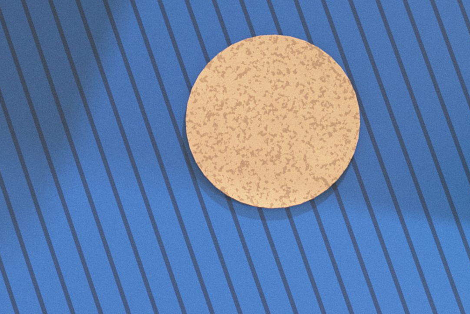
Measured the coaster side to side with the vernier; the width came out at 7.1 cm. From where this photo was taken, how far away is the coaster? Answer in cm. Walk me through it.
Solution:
Physical span = 7.1 cm (as stated)
Endpoints: (195, 82), (350, 160)
Span in pixels = sqrt((350 - 195)^2 + (160 - 82)^2) = 174 px
Focal length ≈ 1580 px
Depth = focal length * physical span / span in pixels = 1580 * 7.1 / 174 = 64.5 cm
